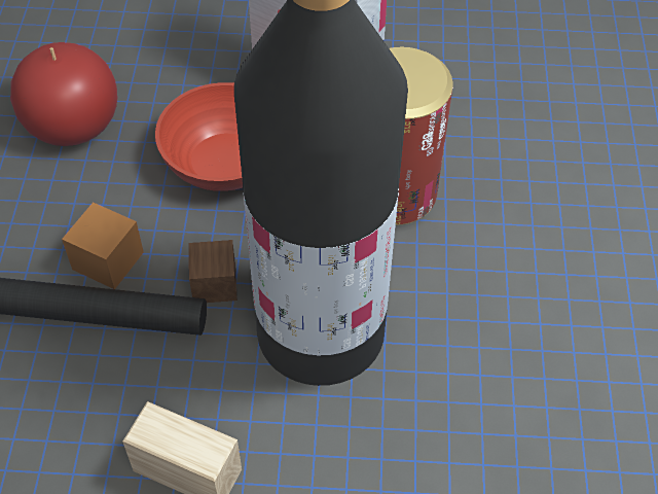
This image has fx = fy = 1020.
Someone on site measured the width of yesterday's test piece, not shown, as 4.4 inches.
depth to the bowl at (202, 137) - 31.5 inches
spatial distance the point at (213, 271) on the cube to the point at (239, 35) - 10.6 inches
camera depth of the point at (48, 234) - 29.6 inches
